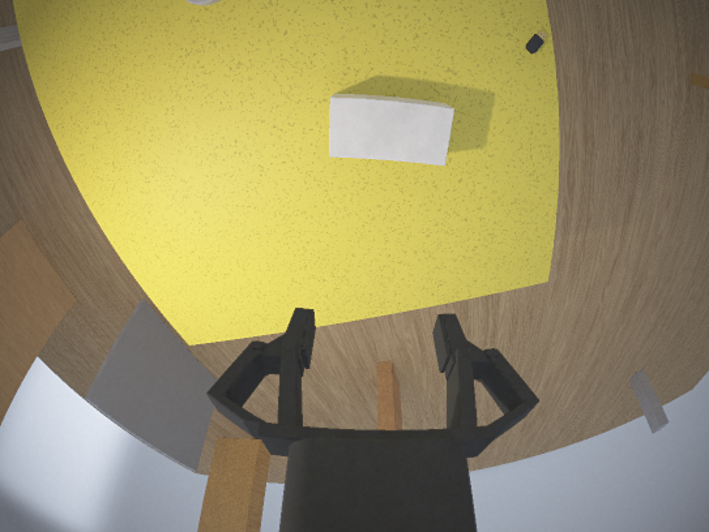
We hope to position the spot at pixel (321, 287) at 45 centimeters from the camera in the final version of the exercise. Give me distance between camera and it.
About 60.4 centimeters
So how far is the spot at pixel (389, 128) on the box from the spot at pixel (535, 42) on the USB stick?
About 26.1 centimeters
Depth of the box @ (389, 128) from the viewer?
About 36.6 centimeters
